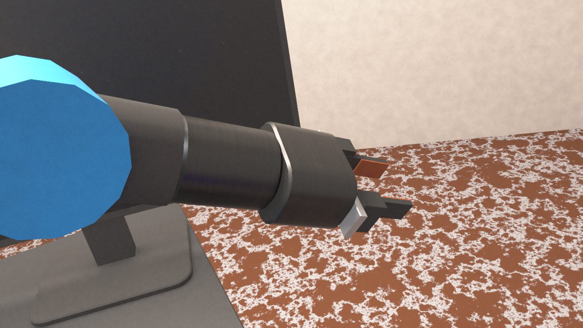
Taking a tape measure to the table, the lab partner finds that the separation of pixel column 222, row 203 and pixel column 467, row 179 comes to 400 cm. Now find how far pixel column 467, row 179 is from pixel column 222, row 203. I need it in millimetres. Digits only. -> 4000
